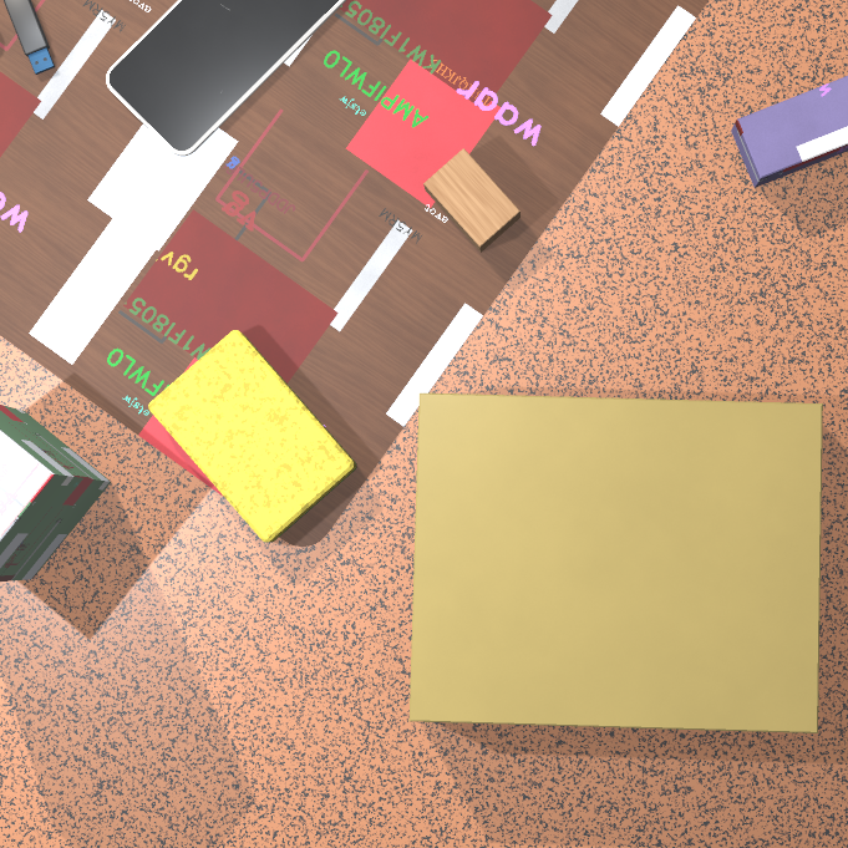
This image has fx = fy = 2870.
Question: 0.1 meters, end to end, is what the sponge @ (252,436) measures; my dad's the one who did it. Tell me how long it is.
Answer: 0.1 meters end to end.

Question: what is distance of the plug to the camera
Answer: Depth: 1.59 meters.

